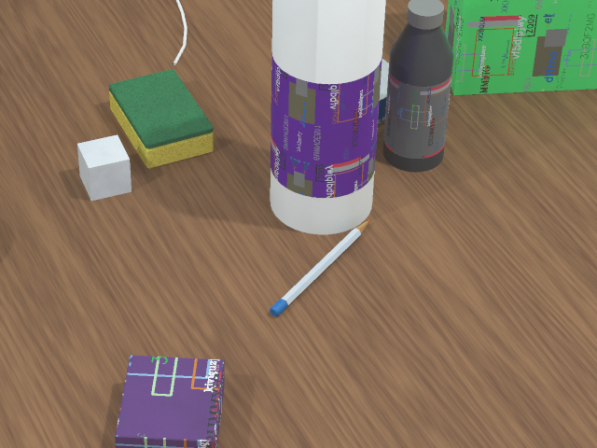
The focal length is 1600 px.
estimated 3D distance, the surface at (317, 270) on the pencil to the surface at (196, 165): 17.8 cm
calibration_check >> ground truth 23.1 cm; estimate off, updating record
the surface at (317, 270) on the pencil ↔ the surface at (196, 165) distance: 23.1 cm
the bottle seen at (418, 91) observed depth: 175.6 cm
